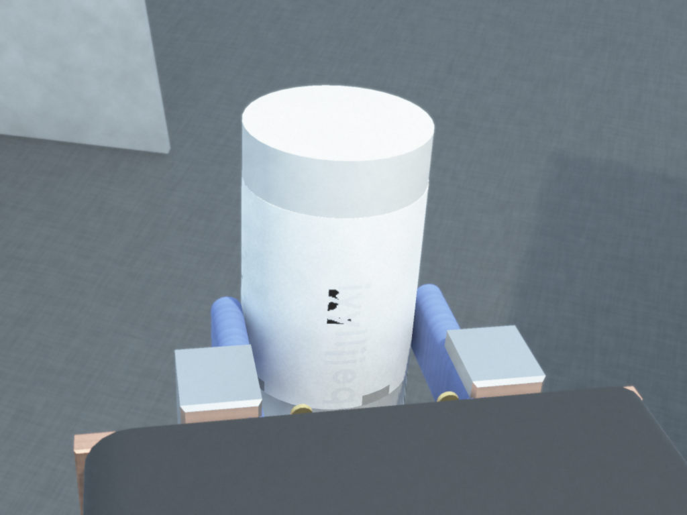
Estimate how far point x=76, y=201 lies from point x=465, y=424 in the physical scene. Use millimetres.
~1434mm
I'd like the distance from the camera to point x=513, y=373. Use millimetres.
~239mm
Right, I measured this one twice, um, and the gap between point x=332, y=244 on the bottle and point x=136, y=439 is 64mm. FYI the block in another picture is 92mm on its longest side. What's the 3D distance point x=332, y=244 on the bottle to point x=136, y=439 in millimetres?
64mm
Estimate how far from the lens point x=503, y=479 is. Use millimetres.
~193mm
